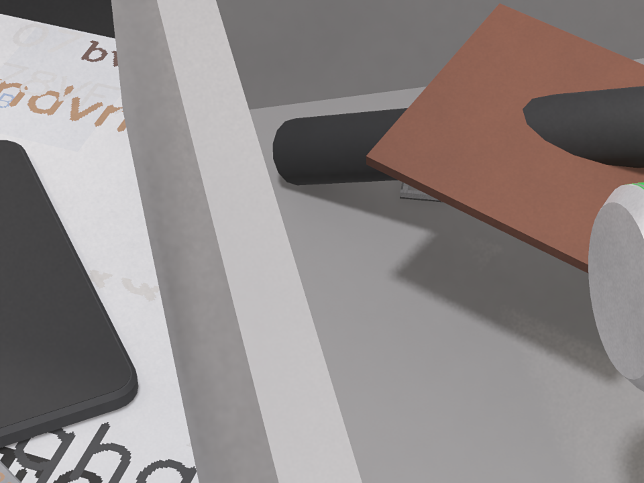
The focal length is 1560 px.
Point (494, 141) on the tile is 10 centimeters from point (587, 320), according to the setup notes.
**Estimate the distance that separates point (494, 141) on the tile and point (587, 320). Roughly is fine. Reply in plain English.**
A straight line from point (494, 141) on the tile to point (587, 320) would be 10 centimeters long.

